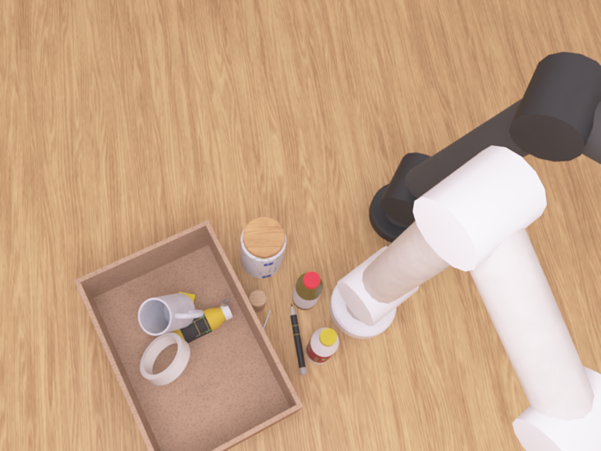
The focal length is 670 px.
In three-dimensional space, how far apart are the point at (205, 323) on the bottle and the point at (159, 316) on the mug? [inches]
3.3
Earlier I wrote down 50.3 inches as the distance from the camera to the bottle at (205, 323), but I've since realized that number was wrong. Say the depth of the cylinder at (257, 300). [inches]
50.2
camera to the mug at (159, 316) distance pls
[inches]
48.8
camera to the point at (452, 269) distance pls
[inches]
54.6
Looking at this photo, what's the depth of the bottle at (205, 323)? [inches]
49.6
